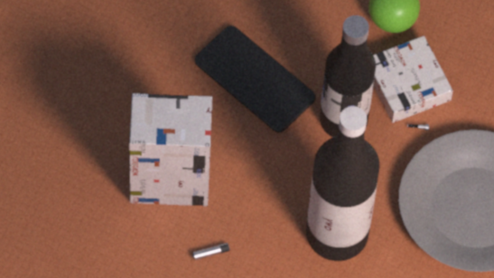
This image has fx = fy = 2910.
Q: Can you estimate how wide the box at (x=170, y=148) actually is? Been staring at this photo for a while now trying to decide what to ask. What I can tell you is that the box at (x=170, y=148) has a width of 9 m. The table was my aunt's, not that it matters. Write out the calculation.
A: 9 m can't be right, so I'll go by the picture.
Depth ≈ 339.3 cm
Endpoints: (130, 148), (210, 151)
Size in the image = √((210 - 130)² + (151 - 148)²) = 80 px
True size = depth × size in the image / focal length = 339.3 × 80 / 2910 = 9.3 cm
